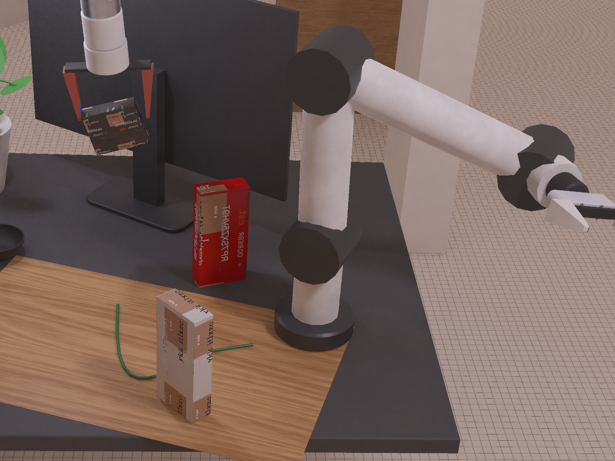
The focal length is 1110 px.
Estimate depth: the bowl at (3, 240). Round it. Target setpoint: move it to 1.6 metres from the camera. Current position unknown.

2 metres

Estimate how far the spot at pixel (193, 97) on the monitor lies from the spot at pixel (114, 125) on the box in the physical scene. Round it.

0.2 metres

